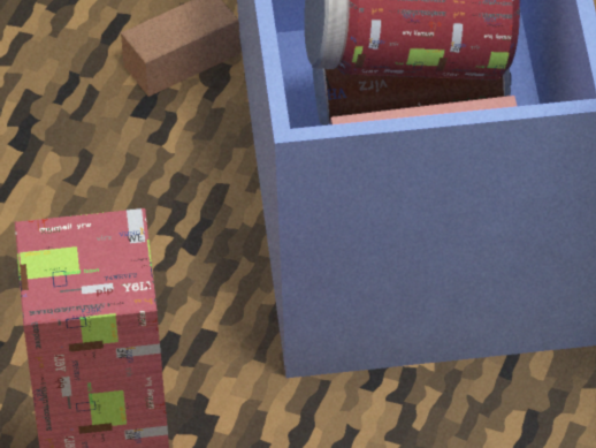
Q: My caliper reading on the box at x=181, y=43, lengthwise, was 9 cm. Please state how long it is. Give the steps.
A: Physical size ≈ 9.0 cm (your figure)
Answer: 9.0 cm
